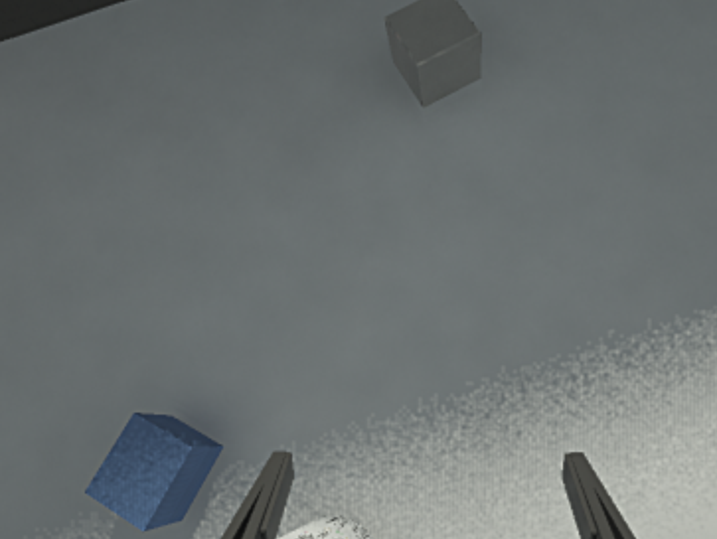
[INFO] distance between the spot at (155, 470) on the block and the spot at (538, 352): 203 millimeters
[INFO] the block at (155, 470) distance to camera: 271 millimeters
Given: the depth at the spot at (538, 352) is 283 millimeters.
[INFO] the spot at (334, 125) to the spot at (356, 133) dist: 17 millimeters
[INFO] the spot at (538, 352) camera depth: 283 millimeters
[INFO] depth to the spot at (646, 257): 285 millimeters
